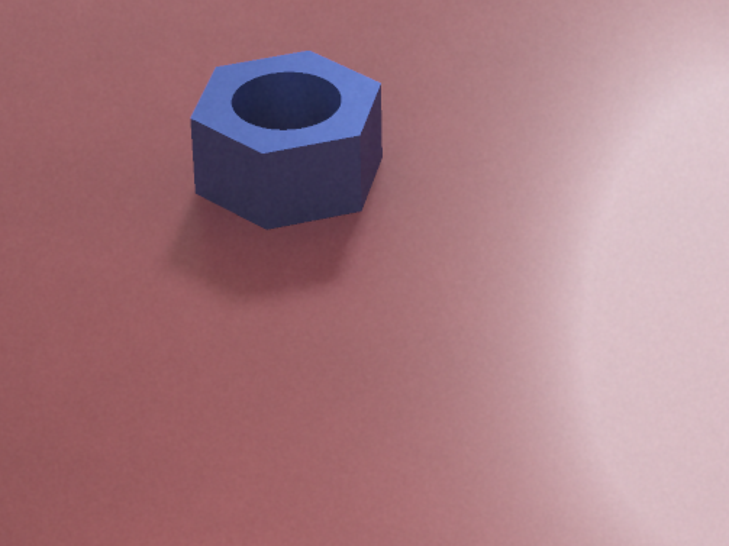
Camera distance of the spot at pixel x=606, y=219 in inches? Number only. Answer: 24.8
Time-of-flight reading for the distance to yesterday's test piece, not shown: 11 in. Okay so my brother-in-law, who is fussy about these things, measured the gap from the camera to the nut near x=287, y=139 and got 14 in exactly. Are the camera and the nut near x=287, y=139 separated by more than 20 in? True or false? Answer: false
